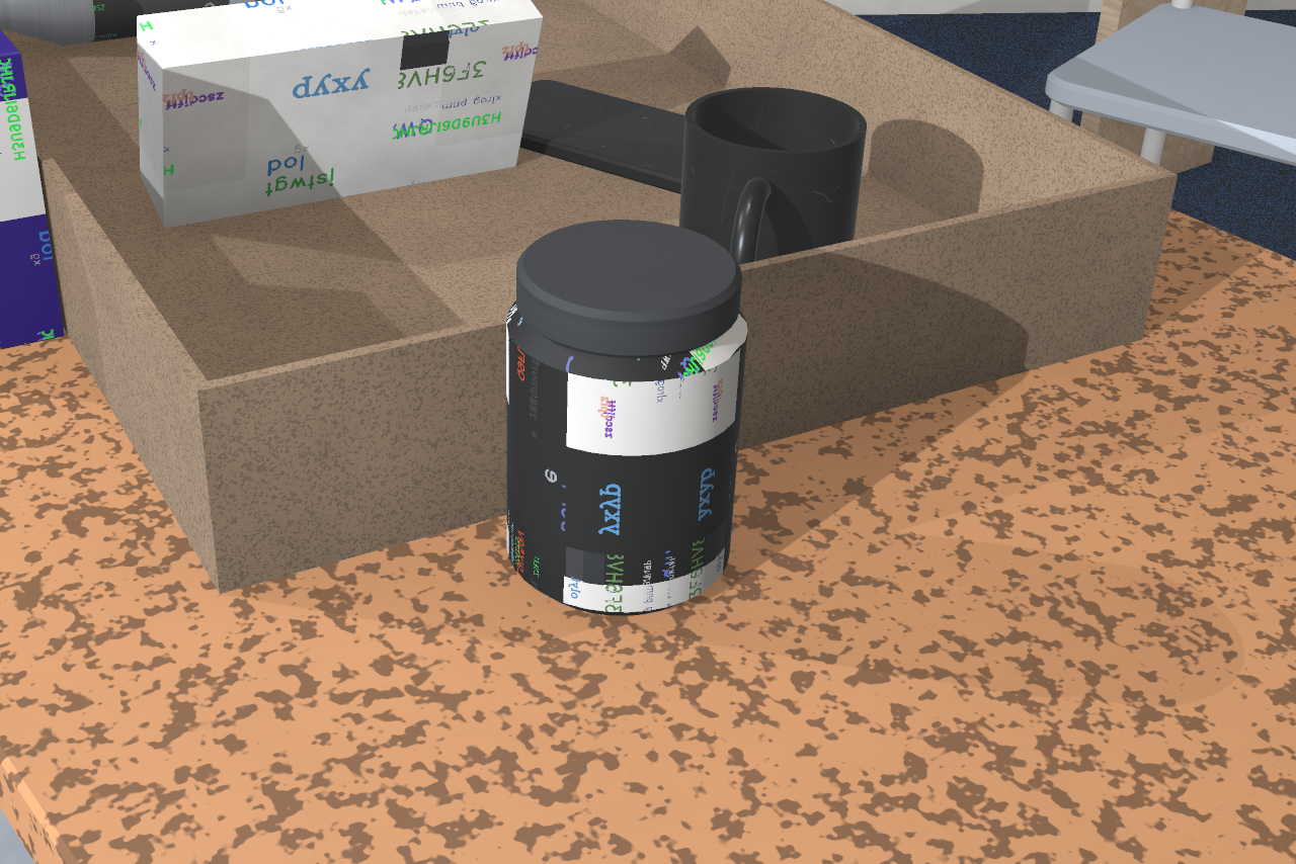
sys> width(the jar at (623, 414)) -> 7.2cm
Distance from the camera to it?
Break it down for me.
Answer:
Actual span ~ 7.2 cm (your figure)
Edge pixels: (506, 417), (740, 417)
Span in pixels = 740 - 506 = 234 px
Focal length ~ 1710 px
Distance = focal length * actual span / span in pixels = 1710 * 7.2 / 234 = 52.6 cm
